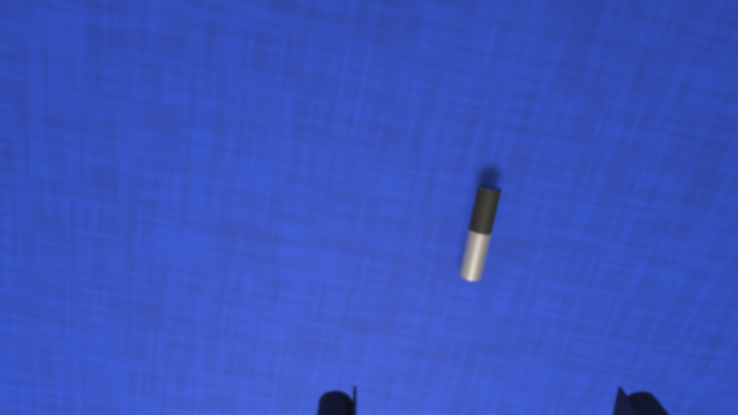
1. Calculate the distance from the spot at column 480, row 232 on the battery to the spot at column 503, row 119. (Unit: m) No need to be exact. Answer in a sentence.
Taking depth into account, the spot at column 480, row 232 on the battery and the spot at column 503, row 119 are 0.05 meters apart.
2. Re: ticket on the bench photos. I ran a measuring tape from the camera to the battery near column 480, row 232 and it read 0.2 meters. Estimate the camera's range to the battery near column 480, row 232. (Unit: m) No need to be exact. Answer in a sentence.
The battery near column 480, row 232 sits 0.2 meters from the camera.
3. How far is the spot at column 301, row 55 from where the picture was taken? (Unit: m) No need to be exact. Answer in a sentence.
The depth of the spot at column 301, row 55 is 0.19 meters.
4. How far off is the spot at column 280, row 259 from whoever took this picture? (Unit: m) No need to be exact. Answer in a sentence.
Relative to the camera, the spot at column 280, row 259 sits at a depth of 0.22 meters.
